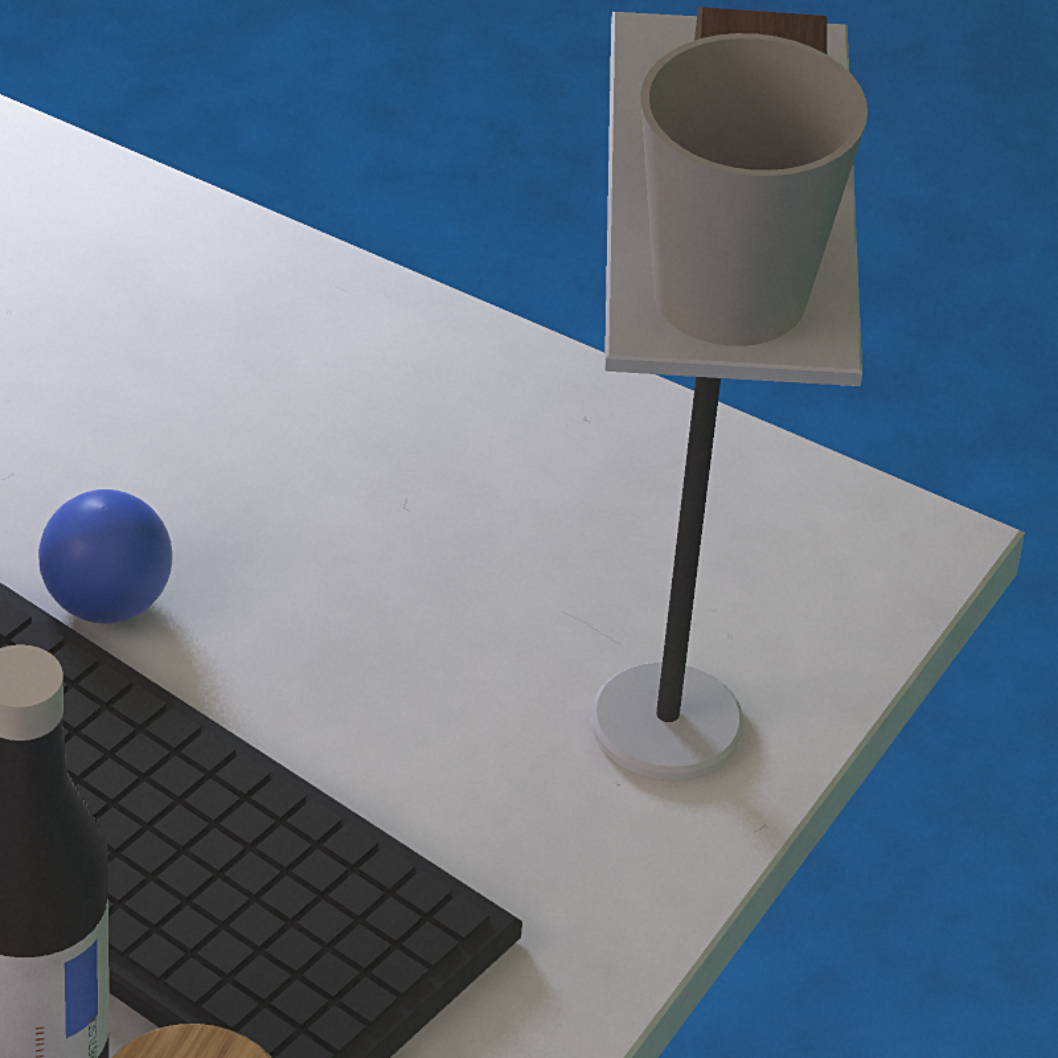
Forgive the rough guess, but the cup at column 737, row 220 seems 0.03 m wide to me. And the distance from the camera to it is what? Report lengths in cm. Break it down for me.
Physical size ~ 6.8 cm
Edges: (648, 195), (846, 182)
Apparent size = sqrt((846 - 648)**2 + (195 - 182)**2) = 198 px
Focal length ~ 4410 px
Depth = focal length * physical size / apparent size = 4410 * 6.8 / 198 = 151.5 cm
